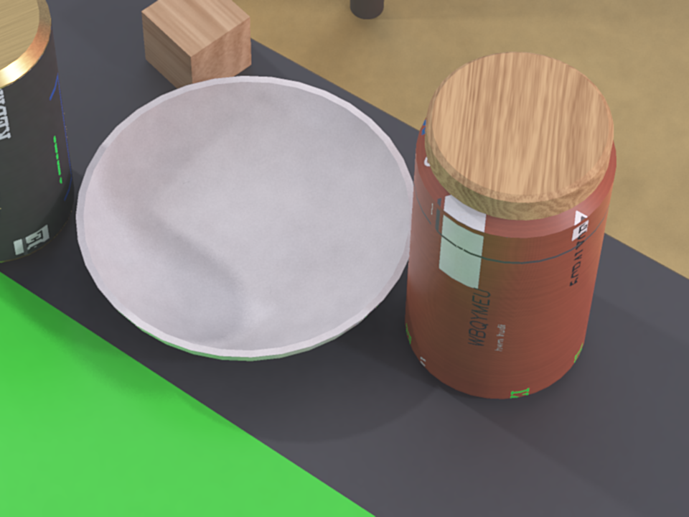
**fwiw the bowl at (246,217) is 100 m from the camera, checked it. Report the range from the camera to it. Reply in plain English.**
100 m can't be right. It looks like about 101.8 centimeters.

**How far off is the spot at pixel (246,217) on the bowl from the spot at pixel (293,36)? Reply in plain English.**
I'd say 96.5 centimeters.

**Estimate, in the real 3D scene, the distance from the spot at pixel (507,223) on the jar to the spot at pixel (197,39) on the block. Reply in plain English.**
Estimated: 21.7 centimeters.

